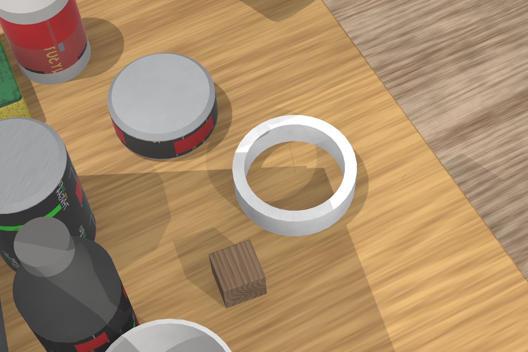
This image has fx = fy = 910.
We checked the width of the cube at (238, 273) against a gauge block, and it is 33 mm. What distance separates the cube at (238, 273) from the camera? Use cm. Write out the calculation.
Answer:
Physical span ≈ 3.3 cm (your figure)
Endpoints: (215, 281), (260, 265)
Span in the image = √((260 − 215)² + (281 − 265)²) = 48 px
Depth = focal length × physical span / span in the image = 910 × 3.3 / 48 = 62.6 cm
